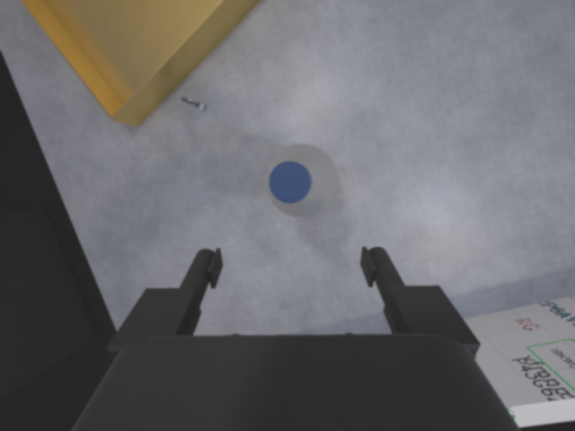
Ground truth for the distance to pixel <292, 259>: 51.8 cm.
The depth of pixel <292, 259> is 51.8 cm.
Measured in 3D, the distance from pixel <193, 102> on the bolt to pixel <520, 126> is 54.7 cm.
